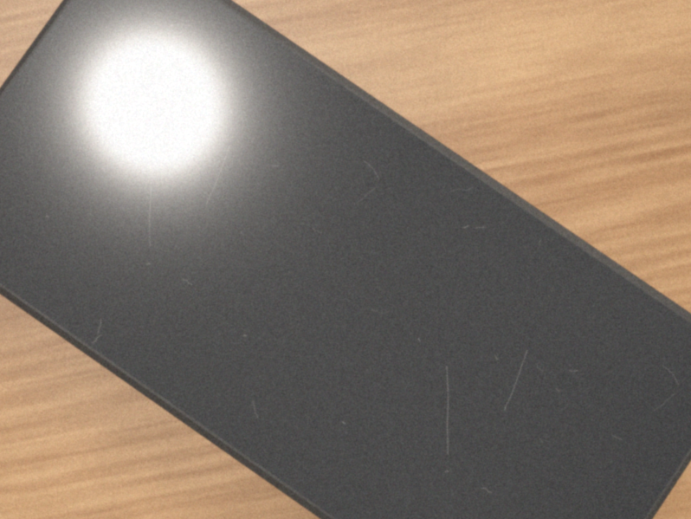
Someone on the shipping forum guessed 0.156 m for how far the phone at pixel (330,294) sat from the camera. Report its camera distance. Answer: Approx. 0.203 m.
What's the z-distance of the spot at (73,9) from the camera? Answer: Approx. 0.203 m.
